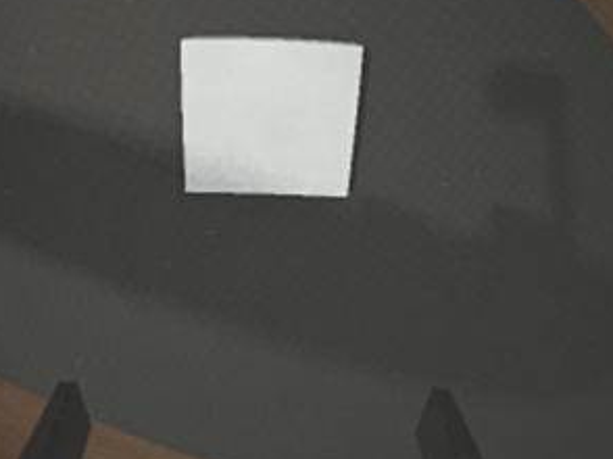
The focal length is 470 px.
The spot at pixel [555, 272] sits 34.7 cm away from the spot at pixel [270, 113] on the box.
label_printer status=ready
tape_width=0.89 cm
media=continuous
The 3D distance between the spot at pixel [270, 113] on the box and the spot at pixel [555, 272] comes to 34.7 cm.
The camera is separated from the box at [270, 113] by 34.3 cm.
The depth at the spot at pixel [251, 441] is 56 cm.
